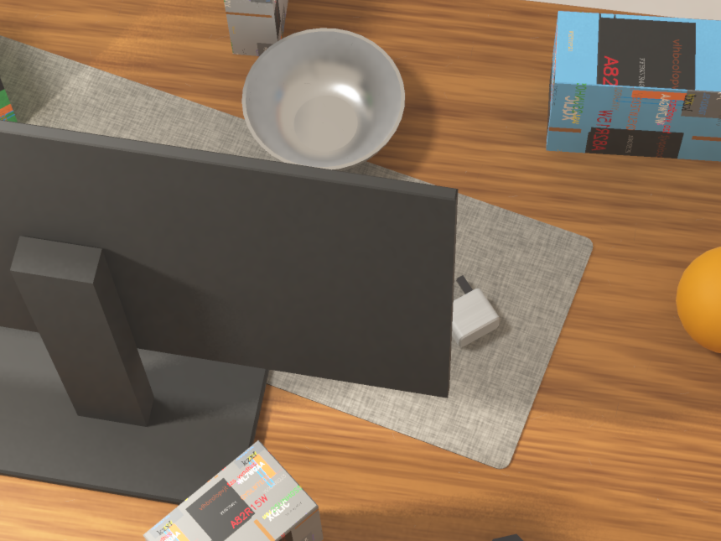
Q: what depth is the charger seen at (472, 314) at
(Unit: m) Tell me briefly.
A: I'd estimate 1.49 m.
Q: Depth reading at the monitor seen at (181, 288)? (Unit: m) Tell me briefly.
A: The camera is 1.28 m from the monitor seen at (181, 288).
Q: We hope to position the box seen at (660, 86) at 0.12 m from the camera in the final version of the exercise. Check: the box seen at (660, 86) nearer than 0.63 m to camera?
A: nope
